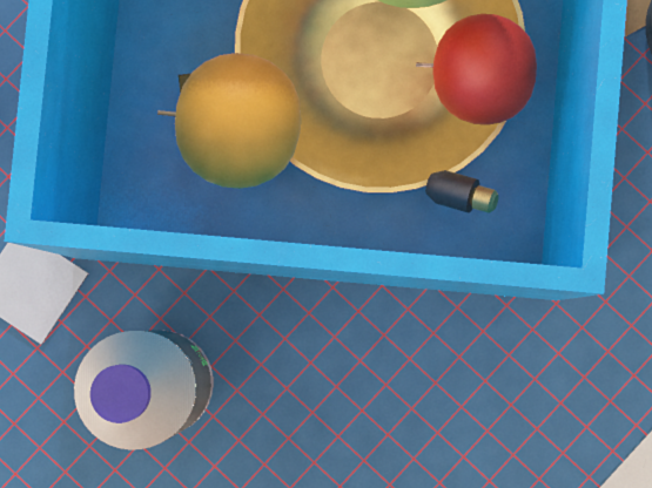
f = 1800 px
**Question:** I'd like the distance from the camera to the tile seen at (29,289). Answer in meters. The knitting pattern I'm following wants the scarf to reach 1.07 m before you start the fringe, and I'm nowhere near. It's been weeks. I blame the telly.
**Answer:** about 1.118 m

